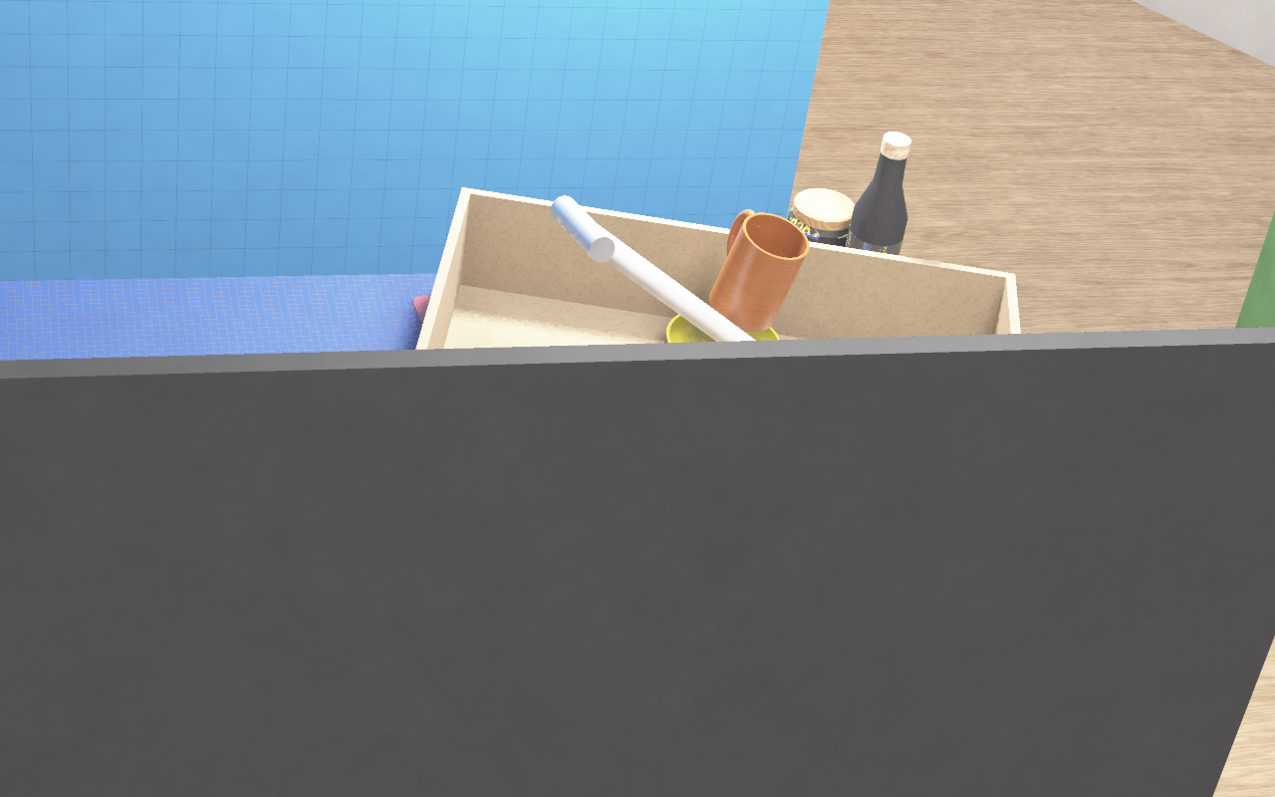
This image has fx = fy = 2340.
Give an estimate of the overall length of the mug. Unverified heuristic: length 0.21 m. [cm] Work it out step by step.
Distance from the camera ~ 240.9 cm
Endpoints: (729, 320), (780, 217)
Span in pixels = sqrt((780 - 729)**2 + (320 - 217)**2) = 115 px
Physical span = distance from the camera * span in pixels / focal length = 240.9 * 115 / 2340 = 11.8 cm
